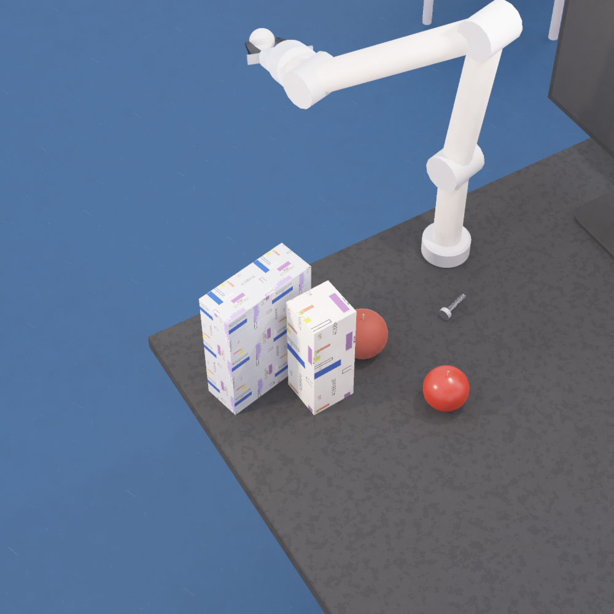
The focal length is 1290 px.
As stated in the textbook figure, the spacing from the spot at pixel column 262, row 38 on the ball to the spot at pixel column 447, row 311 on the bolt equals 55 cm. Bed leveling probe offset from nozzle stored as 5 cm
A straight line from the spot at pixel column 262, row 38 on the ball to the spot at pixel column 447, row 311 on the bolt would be 55 cm long.
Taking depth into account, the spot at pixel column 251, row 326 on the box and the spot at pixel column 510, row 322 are 46 cm apart.
